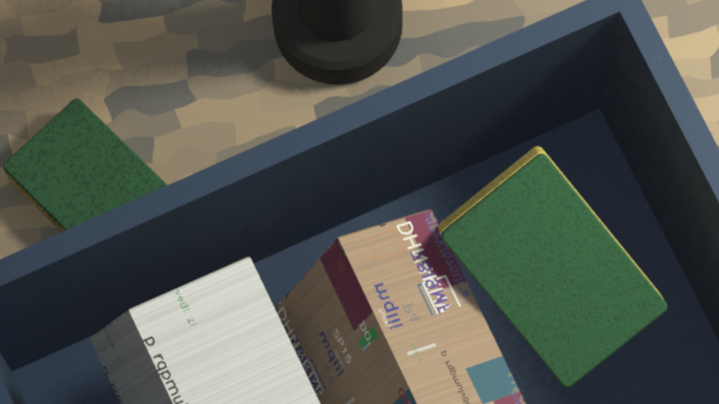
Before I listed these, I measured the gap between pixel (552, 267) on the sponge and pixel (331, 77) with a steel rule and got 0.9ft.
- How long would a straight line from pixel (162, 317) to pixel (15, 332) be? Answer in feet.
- 0.6ft
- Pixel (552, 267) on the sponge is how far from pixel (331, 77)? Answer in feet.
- 0.9ft
